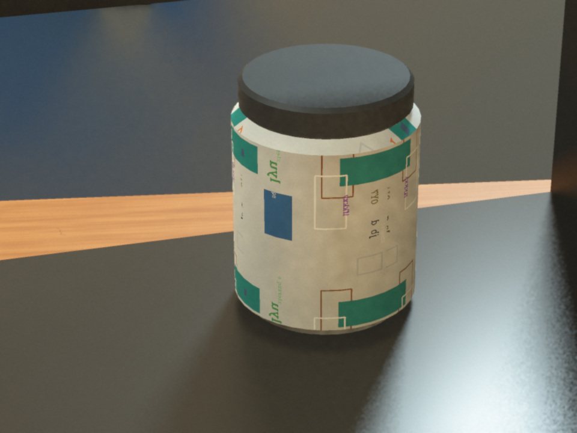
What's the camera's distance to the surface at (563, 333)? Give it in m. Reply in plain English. 0.739 m from the camera.
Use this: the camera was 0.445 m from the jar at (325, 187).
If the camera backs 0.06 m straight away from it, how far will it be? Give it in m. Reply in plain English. That would be 0.505 m.
